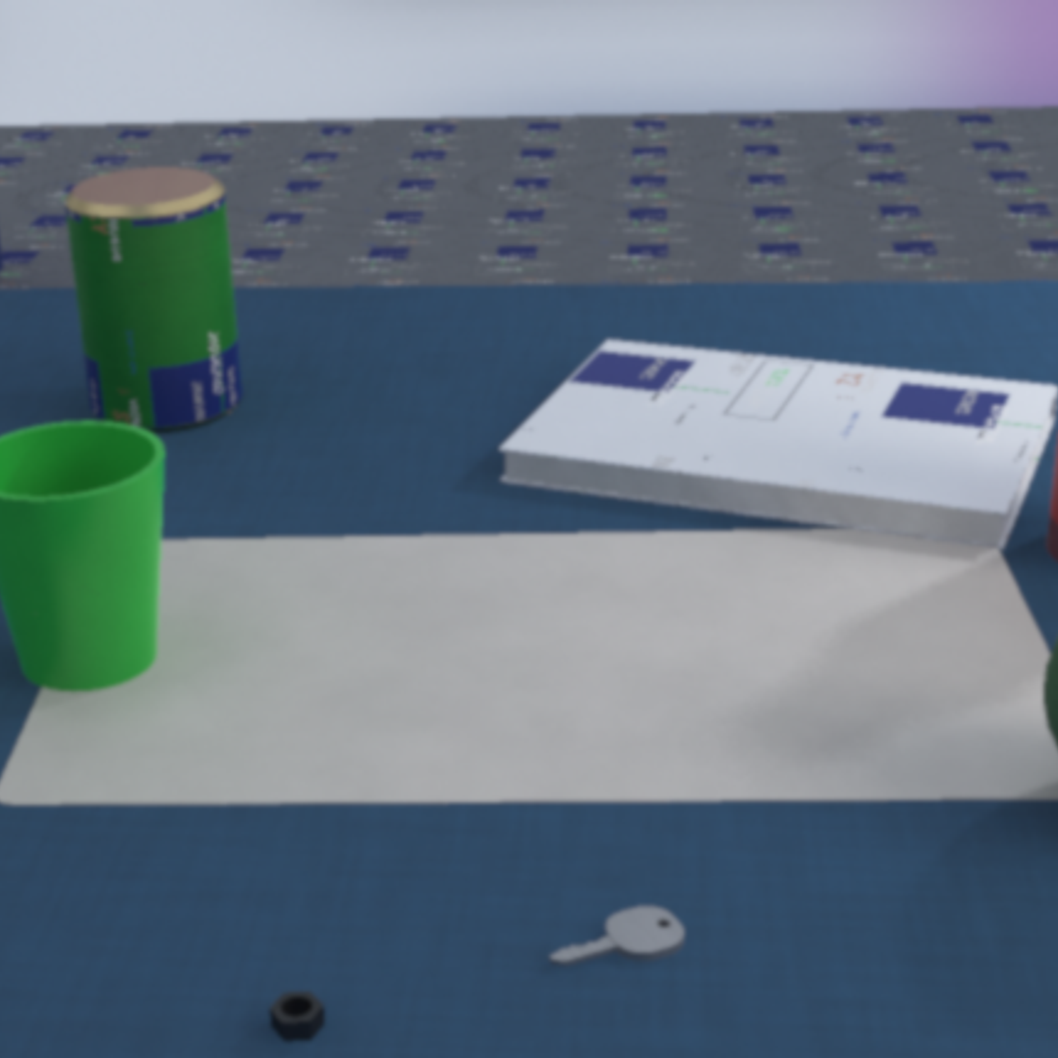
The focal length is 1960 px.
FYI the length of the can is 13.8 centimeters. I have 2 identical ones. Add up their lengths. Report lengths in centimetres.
27.6 cm
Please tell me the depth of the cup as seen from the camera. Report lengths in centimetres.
~74.6 cm
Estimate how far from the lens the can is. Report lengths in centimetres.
~99.1 cm
